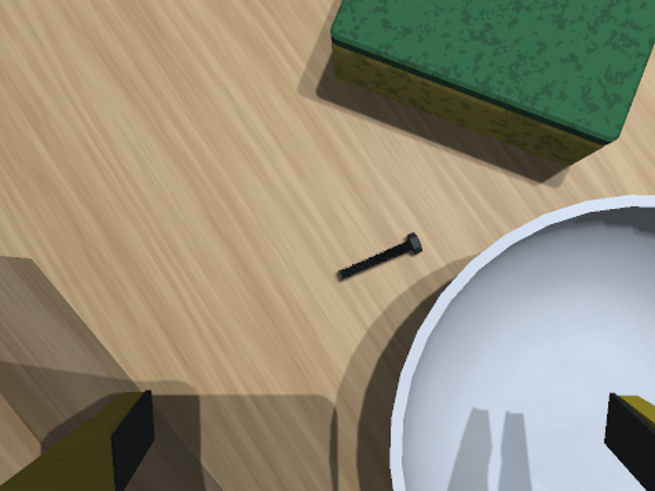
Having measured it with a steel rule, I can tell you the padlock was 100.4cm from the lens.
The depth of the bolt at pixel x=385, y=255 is 17.6cm.
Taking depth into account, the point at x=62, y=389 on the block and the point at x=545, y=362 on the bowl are 14.5cm apart.
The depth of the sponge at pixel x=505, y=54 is 15cm.
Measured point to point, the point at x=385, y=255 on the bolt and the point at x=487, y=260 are 4.6cm apart.
